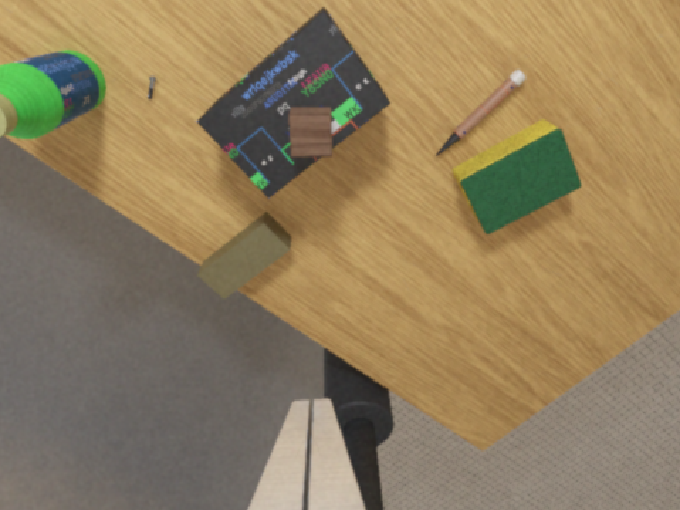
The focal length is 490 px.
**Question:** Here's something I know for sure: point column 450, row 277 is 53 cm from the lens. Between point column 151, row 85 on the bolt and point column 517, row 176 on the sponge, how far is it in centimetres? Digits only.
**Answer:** 33

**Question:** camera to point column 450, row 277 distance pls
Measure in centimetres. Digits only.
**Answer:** 53

